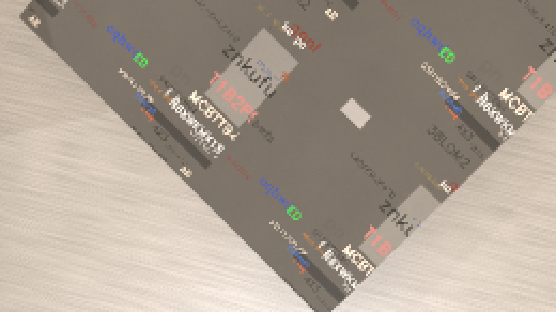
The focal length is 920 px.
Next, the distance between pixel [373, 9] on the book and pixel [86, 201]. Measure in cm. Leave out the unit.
11.8
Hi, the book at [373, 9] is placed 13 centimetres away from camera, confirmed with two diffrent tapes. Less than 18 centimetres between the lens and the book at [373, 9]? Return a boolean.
true
